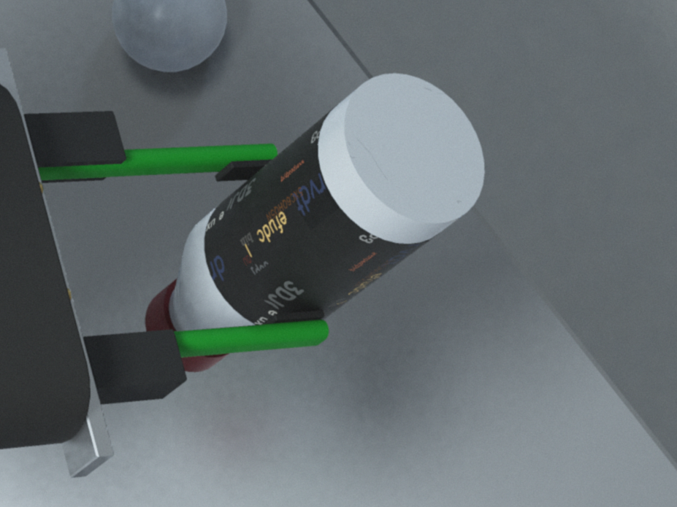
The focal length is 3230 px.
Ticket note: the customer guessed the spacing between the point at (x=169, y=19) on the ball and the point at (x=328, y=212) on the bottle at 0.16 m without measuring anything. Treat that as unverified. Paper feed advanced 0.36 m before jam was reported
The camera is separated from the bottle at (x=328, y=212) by 0.96 m.
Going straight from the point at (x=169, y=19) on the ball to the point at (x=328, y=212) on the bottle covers 0.25 m.
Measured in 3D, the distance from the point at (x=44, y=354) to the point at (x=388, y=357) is 0.3 m.
